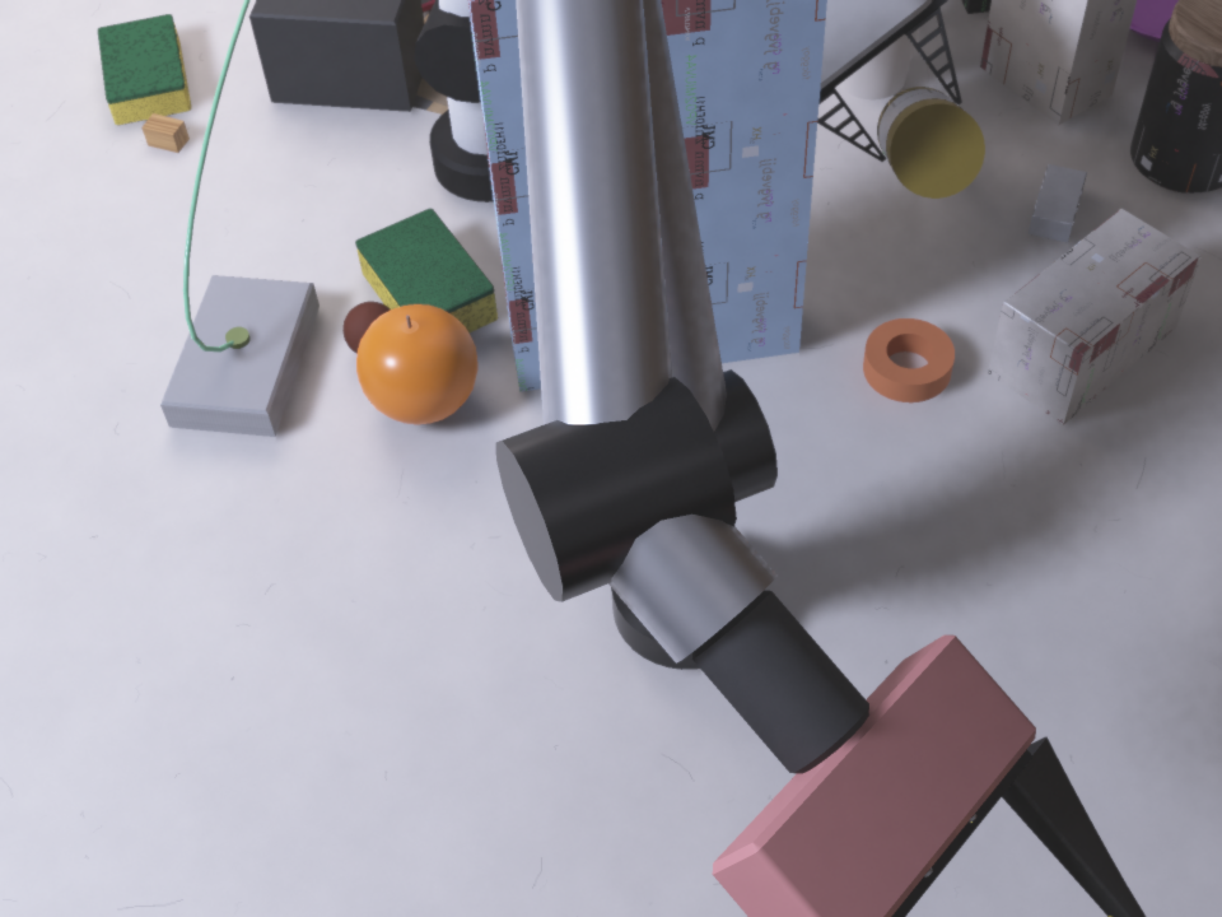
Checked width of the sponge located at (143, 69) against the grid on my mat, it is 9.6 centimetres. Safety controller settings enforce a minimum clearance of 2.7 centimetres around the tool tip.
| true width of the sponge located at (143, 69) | 9.6 centimetres |
